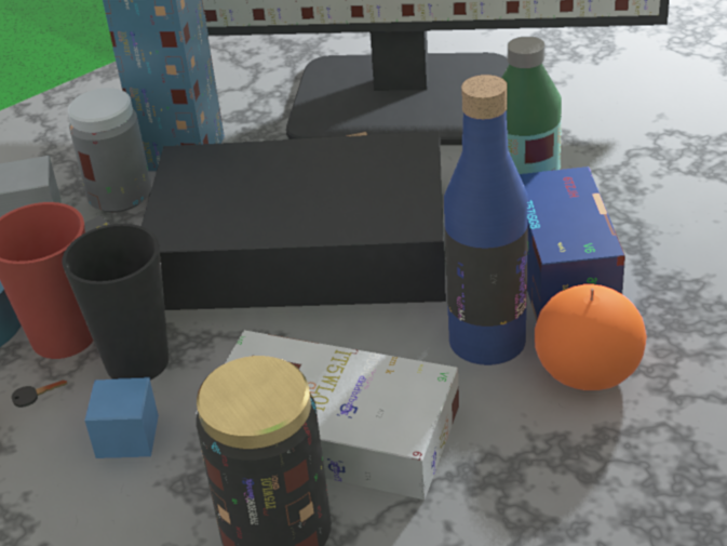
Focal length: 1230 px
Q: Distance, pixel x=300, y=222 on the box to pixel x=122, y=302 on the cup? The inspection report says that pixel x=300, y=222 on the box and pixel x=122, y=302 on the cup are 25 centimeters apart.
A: The stated value is 25 centimeters.
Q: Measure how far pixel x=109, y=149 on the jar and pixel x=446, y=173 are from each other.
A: I get 43.7 centimeters.
